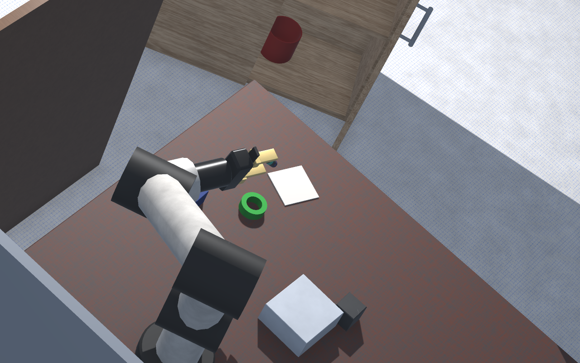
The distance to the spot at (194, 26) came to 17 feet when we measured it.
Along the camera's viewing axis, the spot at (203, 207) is 14 feet out.
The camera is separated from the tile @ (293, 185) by 14 feet.
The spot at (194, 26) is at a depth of 17 feet.
